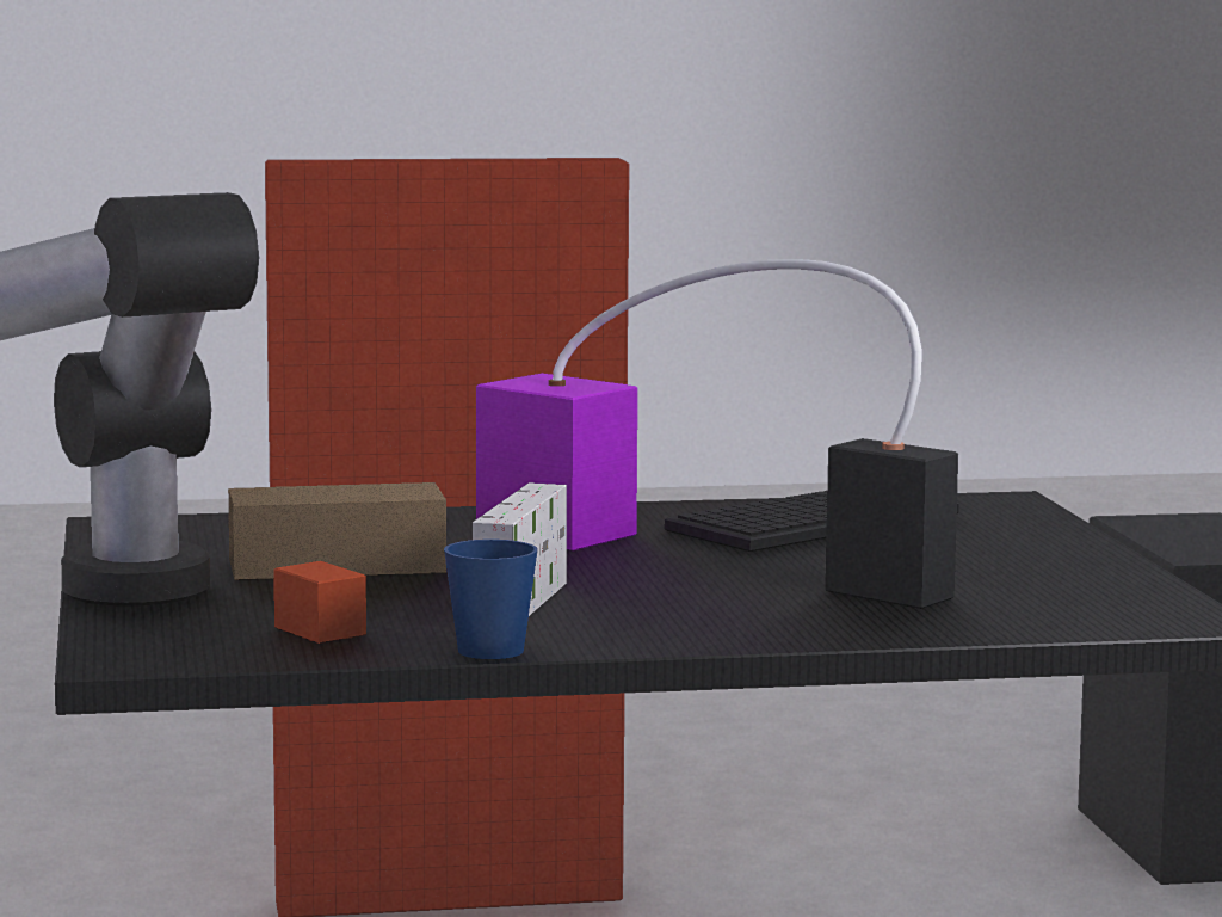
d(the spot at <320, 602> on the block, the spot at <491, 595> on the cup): 0.16 metres
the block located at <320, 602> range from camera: 2.44 metres
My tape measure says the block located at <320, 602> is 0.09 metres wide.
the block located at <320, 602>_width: 0.09 metres
